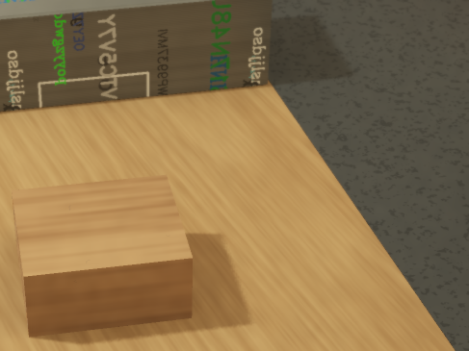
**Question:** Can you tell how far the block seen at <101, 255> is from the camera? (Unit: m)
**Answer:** The distance between the lens and the block seen at <101, 255> is 0.344 m.

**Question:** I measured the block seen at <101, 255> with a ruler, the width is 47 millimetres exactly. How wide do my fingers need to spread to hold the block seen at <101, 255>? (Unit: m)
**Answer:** Width-wise, the block seen at <101, 255> comes in at 0.047 m.

